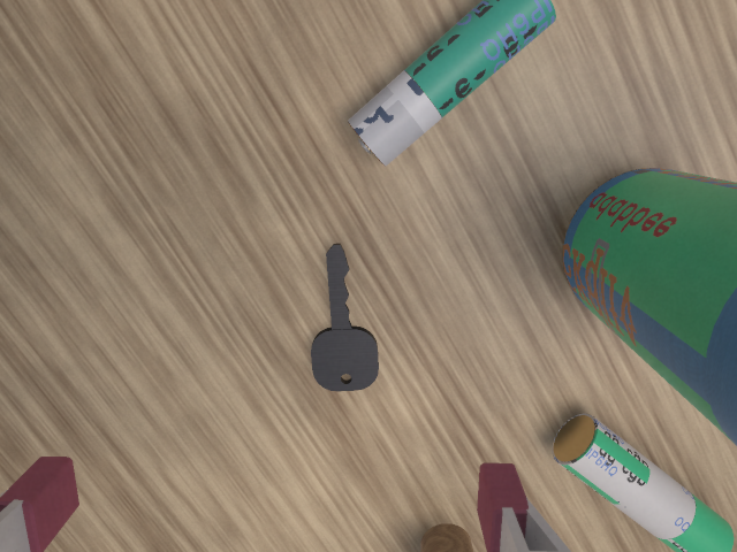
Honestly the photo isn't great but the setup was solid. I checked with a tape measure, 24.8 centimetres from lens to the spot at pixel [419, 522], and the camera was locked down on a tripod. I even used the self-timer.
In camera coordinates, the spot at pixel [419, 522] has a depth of 24.8 centimetres.
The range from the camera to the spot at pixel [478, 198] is 20.9 centimetres.
